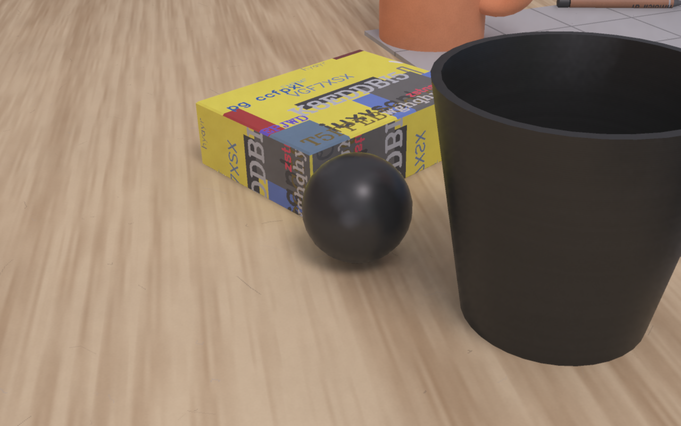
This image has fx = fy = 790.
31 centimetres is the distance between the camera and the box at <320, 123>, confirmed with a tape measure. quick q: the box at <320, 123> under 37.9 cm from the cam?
Yes
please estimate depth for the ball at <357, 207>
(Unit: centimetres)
25.3
